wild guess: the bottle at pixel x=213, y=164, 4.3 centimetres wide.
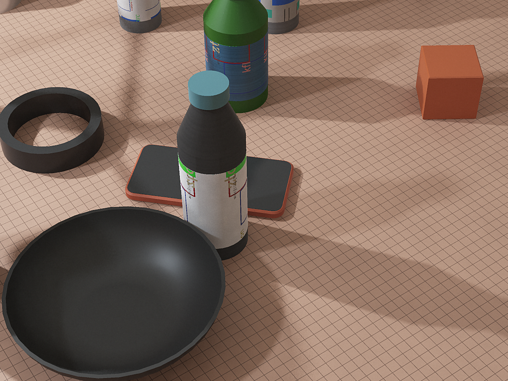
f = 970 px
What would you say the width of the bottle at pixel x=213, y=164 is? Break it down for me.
Distance from the camera ≈ 74.1 cm
Opposite edges: (179, 166), (246, 164)
Size in the image = √((246 − 179)² + (166 − 164)²) = 67 px
Real size = distance from the camera × size in the image / focal length = 74.1 × 67 / 970 = 5.1 cm
